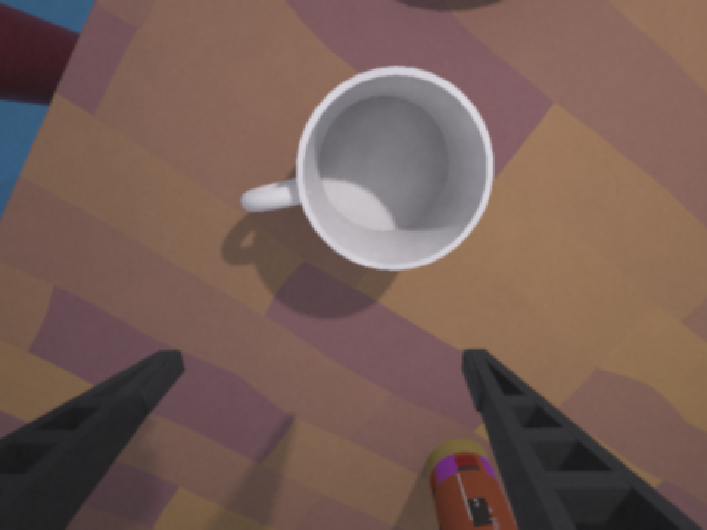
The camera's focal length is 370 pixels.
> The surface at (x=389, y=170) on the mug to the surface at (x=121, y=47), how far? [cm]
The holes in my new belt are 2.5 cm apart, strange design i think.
About 17.1 cm
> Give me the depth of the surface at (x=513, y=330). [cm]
About 28 cm
